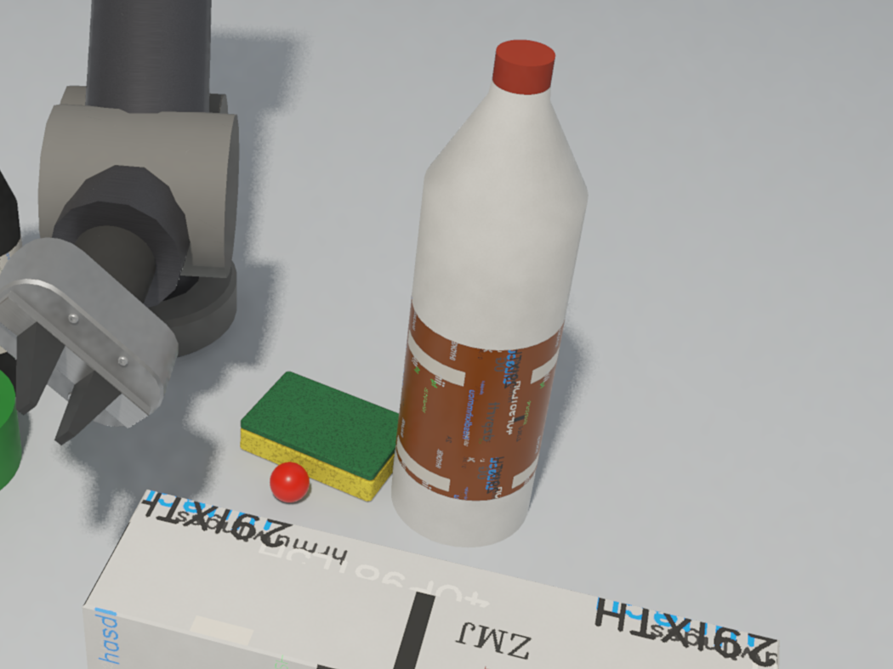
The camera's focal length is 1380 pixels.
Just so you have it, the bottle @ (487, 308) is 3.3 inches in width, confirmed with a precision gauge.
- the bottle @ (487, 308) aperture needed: 3.3 inches
